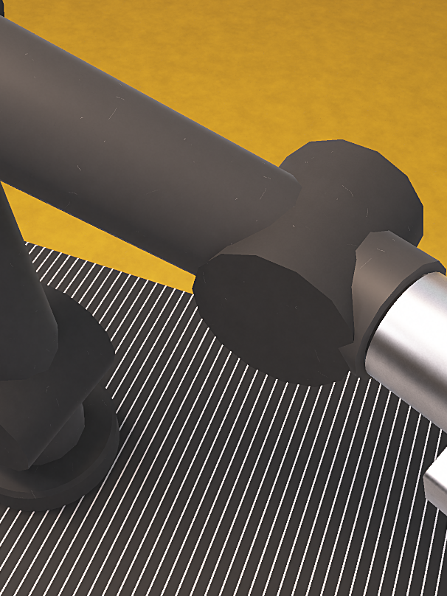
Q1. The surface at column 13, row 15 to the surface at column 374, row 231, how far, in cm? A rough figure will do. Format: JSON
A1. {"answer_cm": 271}

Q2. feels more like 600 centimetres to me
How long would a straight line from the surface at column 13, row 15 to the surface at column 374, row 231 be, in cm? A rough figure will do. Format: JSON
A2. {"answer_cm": 271}

